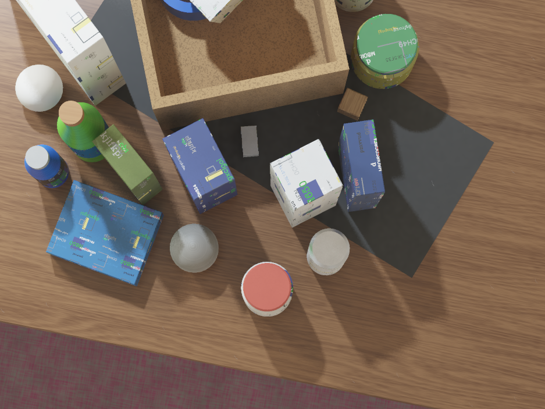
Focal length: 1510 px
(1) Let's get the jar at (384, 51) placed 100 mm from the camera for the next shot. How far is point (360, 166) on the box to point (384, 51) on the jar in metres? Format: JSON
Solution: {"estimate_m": 0.19}
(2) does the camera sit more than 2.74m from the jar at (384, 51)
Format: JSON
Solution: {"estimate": false}
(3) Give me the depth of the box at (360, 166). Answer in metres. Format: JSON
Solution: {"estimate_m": 1.93}
